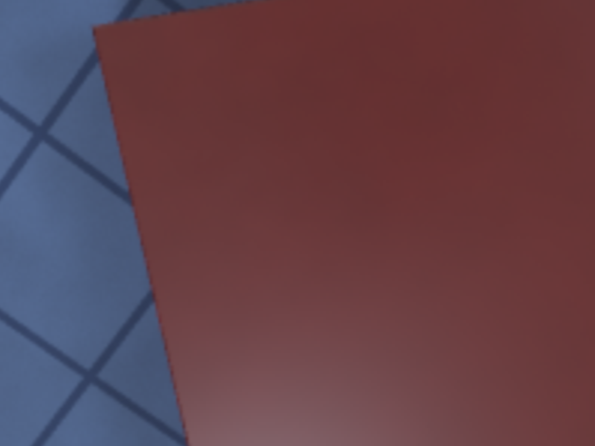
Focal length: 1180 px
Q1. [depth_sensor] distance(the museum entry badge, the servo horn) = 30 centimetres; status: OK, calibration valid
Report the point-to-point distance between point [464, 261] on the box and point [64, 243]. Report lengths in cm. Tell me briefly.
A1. It comes to 11.1 centimeters.

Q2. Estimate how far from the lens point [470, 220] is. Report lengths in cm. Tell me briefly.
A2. Roughly 28.7 centimeters from the viewpoint.

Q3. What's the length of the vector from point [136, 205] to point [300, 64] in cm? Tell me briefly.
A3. My estimate is 5.2 centimeters.

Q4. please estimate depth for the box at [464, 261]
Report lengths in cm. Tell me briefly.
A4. 28.9 centimeters.

